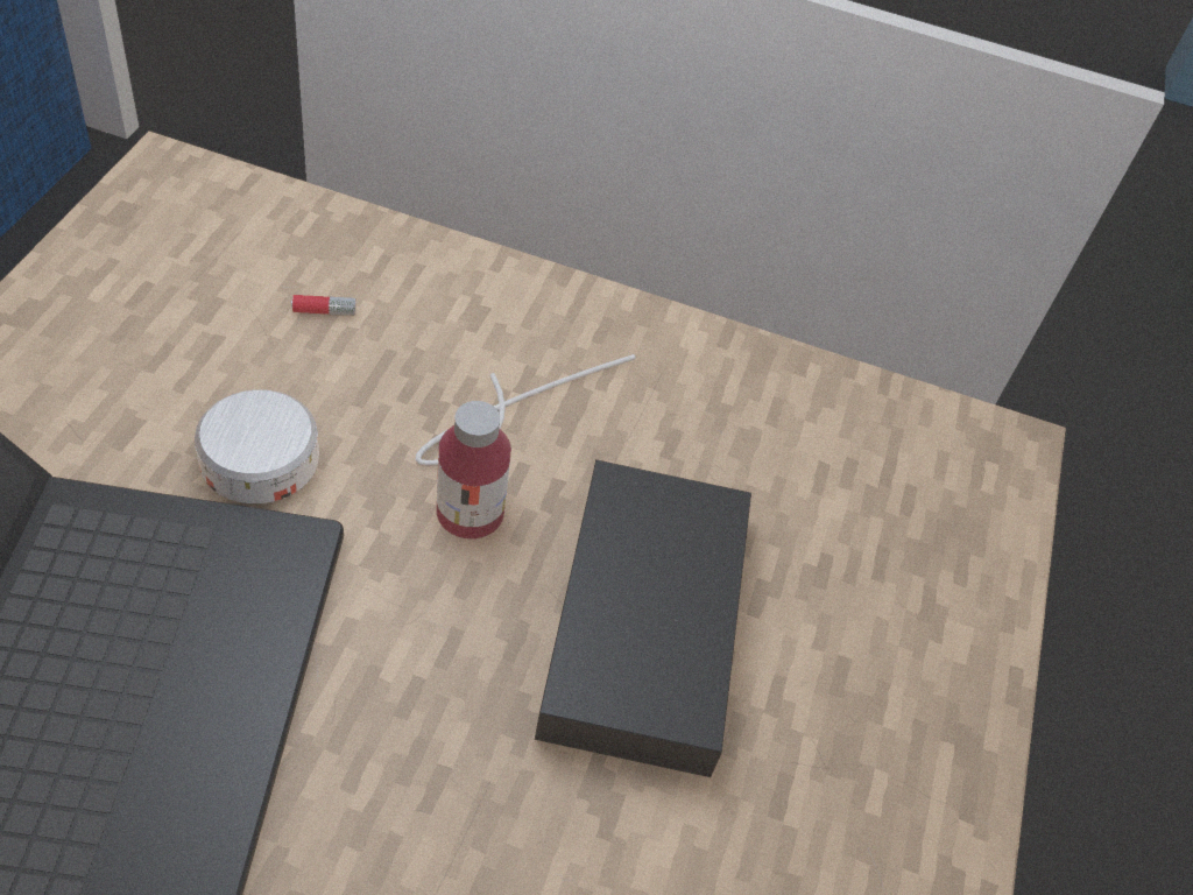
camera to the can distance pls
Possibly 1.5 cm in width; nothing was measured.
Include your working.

Real size ≈ 8.3 cm
Endpoints: (197, 455), (317, 438)
Apparent size = √((317 - 197)² + (455 - 438)²) = 121 px
Focal length ≈ 1250 px
Depth = focal length · real size / apparent size = 1250 · 8.3 / 121 = 85.7 cm
